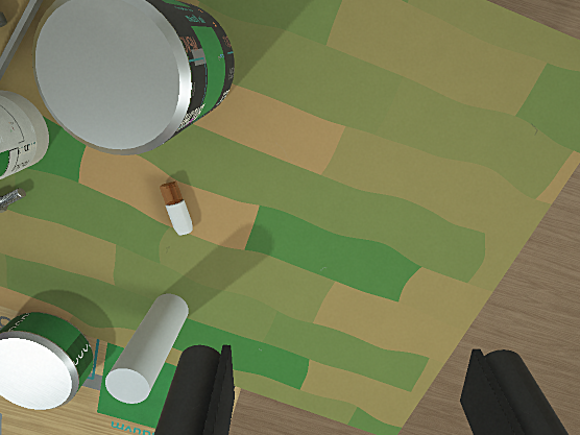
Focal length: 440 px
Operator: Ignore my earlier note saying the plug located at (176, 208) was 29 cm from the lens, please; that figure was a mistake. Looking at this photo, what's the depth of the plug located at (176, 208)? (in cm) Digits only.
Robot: 32.6
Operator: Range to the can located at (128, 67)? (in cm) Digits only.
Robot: 19.3
